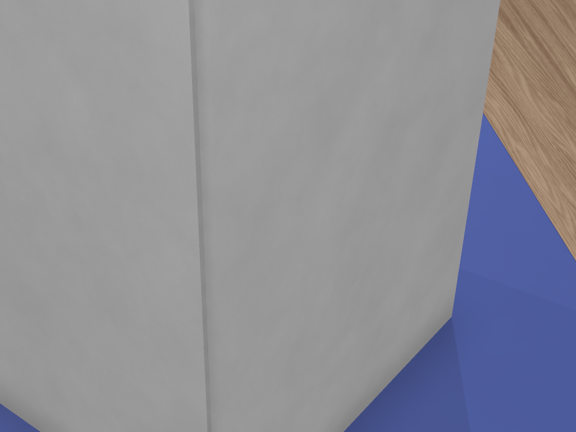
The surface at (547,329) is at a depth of 92 centimeters.
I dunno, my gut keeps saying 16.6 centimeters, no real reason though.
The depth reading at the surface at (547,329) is 92 centimeters.
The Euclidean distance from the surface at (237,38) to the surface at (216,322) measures 16.9 centimeters.
